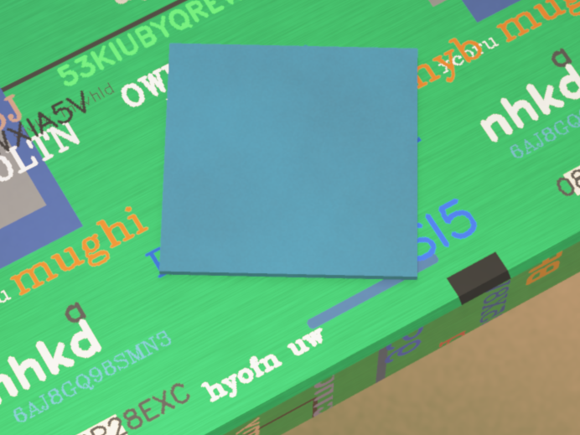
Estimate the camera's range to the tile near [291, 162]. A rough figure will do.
around 76 centimeters

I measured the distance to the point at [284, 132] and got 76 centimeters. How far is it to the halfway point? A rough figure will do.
38 centimeters

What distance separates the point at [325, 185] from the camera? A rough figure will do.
around 75 centimeters

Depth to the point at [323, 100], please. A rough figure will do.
around 76 centimeters

